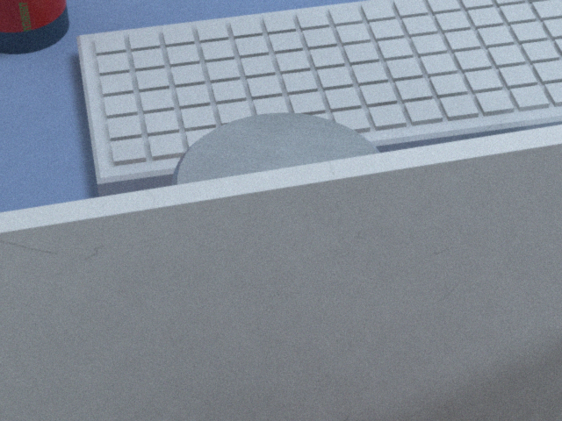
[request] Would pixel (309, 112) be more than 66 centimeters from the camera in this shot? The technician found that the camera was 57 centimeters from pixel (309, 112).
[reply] no
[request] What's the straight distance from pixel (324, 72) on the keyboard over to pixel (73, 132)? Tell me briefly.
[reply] The Euclidean distance from pixel (324, 72) on the keyboard to pixel (73, 132) measures 11 centimeters.
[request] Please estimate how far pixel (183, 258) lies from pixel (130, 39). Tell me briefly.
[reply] As the crow flies, pixel (183, 258) to pixel (130, 39) is 34 centimeters.
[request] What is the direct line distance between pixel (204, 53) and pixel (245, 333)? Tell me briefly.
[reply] A straight line from pixel (204, 53) to pixel (245, 333) would be 32 centimeters long.
